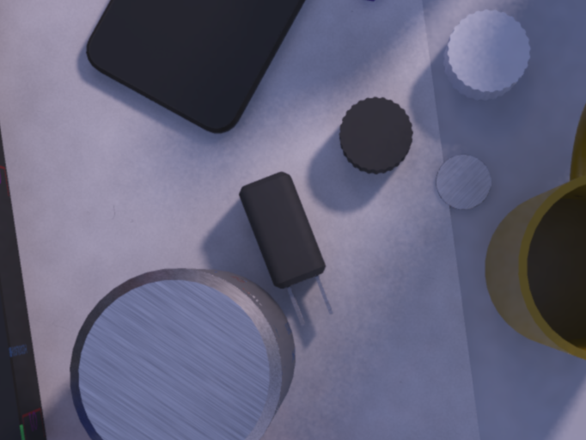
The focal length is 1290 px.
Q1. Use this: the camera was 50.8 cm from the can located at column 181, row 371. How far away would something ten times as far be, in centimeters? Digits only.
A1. 508

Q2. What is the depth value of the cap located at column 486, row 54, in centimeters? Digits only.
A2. 60.5

